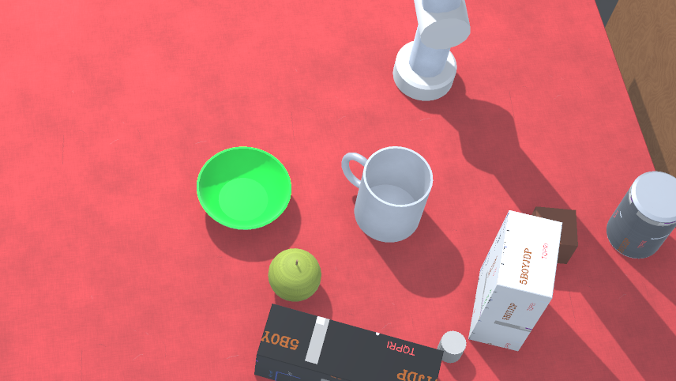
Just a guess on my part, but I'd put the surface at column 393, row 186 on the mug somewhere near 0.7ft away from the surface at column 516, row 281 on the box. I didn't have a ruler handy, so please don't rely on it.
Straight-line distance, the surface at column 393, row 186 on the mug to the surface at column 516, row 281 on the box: 0.9ft.
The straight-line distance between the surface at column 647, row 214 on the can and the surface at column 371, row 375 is 1.3ft.
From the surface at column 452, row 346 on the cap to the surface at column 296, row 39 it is 1.7ft.
